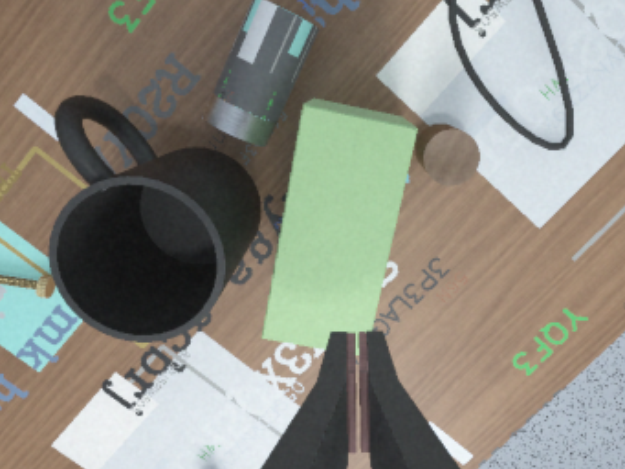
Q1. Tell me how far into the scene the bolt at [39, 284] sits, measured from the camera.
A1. ~31.2 centimeters

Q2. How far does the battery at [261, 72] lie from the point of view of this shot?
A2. ~25.5 centimeters

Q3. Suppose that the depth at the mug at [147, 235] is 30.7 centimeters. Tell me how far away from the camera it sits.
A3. 30.7 centimeters

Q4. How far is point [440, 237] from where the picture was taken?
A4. ~30.3 centimeters

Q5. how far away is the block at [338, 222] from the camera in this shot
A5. ~23 centimeters

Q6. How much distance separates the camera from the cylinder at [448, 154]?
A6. ~25.5 centimeters

